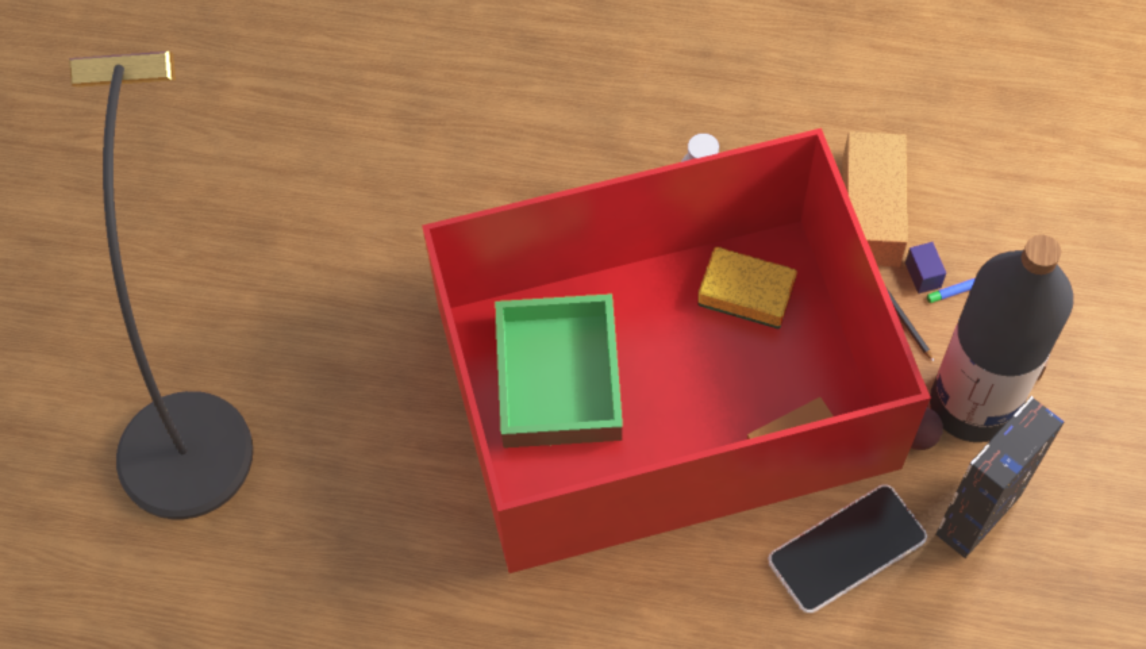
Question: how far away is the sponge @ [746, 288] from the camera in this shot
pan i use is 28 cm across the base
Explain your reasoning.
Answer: Actual size ≈ 8.7 cm
Edge pixels: (706, 276), (788, 299)
Apparent size = √((788 − 706)² + (299 − 276)²) = 85 px
Focal length ≈ 1700 px
Distance = focal length × actual size / apparent size = 1700 × 8.7 / 85 = 174.0 cm
